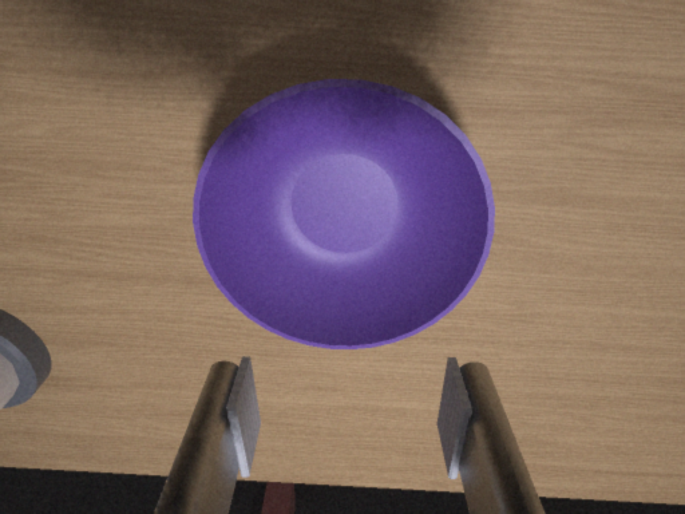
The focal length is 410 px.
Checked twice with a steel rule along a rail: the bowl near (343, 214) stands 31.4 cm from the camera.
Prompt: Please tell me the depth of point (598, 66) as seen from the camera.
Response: 26.2 cm

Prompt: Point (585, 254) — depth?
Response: 33.2 cm

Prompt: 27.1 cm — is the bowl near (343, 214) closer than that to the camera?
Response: no

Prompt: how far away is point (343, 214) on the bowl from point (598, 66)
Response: 19.1 cm

